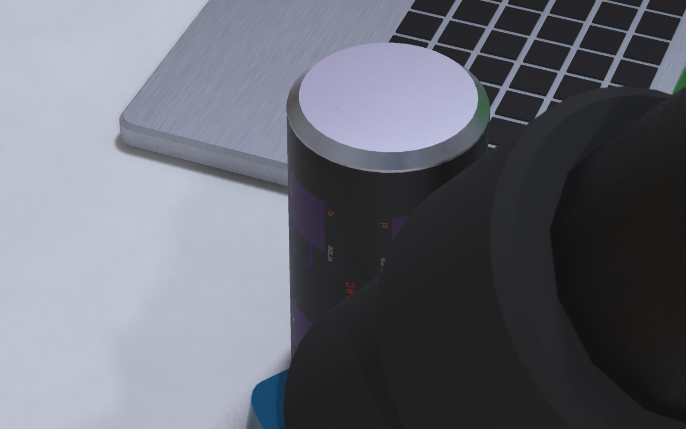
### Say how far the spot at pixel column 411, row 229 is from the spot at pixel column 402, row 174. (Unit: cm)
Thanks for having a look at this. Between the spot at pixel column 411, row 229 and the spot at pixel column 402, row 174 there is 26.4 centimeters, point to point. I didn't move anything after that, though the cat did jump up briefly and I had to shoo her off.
The direct distance between the spot at pixel column 411, row 229 and the spot at pixel column 402, row 174 works out to 26.4 centimeters.

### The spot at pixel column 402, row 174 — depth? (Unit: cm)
Measured from the camera, the spot at pixel column 402, row 174 is 63.8 centimeters away.

